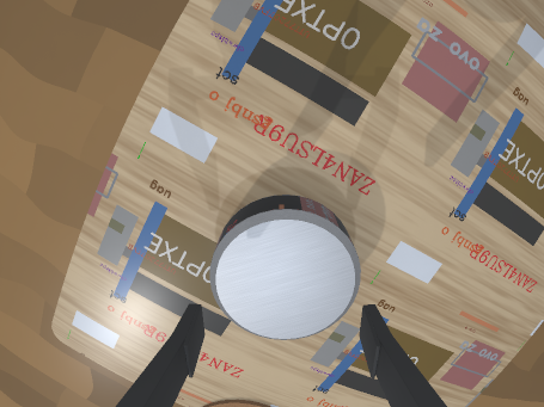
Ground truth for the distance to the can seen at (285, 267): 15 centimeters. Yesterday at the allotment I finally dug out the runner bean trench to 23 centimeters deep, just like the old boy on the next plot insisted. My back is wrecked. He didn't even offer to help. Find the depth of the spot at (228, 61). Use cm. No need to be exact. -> approx. 15 centimeters
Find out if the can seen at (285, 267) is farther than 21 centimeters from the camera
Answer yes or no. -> no
